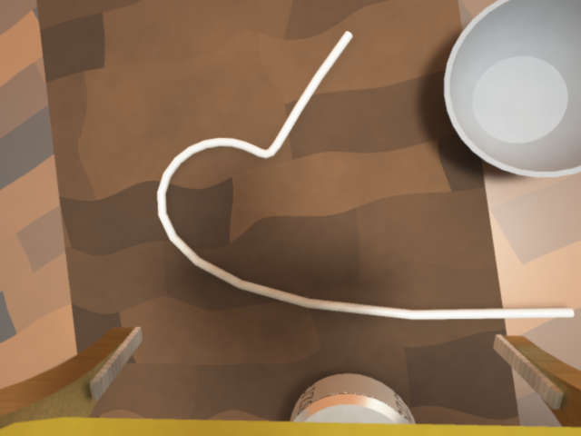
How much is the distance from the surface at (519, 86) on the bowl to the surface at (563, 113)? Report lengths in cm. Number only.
3

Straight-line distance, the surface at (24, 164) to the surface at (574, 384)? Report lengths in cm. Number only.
35.1

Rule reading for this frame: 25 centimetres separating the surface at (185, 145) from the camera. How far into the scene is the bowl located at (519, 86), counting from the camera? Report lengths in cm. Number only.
20.9

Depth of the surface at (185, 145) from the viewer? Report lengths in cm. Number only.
25

